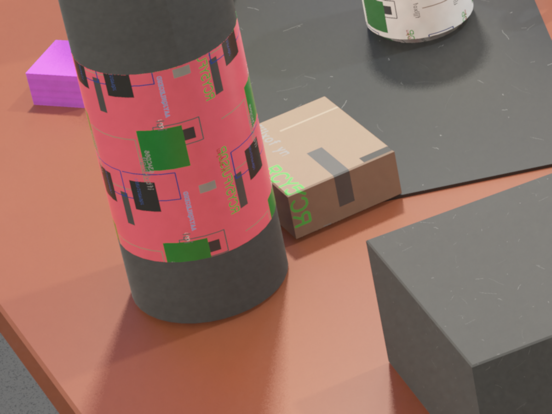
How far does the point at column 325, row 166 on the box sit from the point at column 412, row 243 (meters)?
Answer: 0.17
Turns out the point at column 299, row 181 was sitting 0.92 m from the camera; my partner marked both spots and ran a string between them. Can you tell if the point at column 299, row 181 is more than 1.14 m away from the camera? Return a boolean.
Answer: False
